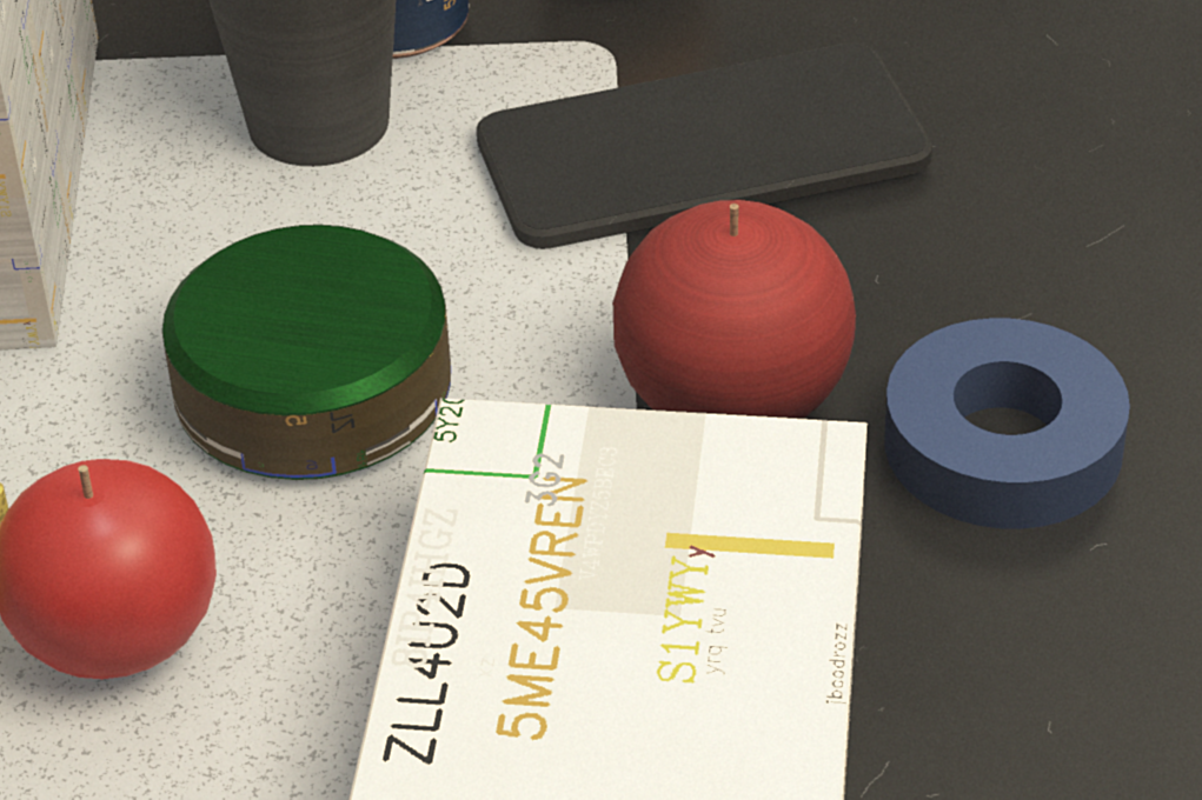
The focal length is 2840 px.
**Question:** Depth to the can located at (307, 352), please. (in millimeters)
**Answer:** approximately 832 mm

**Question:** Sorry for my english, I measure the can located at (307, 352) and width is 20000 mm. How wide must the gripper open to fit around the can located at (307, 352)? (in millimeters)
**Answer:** I think there's been a mix-up: it looks like 83 mm, not 20000 mm.

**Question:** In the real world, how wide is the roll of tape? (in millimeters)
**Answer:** approximately 70 mm

